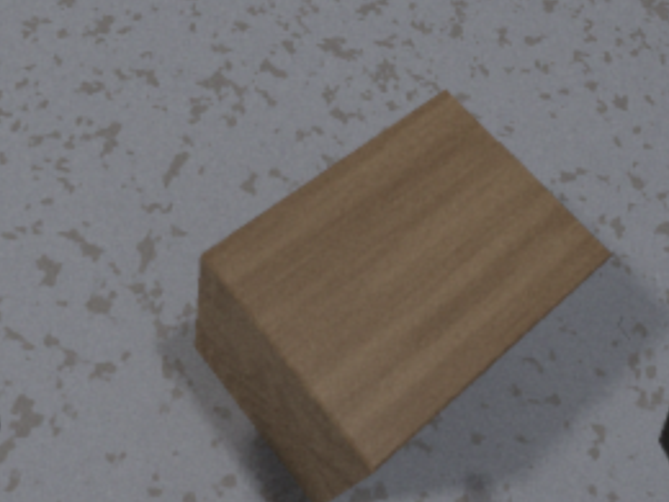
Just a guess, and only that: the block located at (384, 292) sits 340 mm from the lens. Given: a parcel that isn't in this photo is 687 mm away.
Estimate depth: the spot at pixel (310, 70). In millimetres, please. 240
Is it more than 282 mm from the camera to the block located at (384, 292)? no
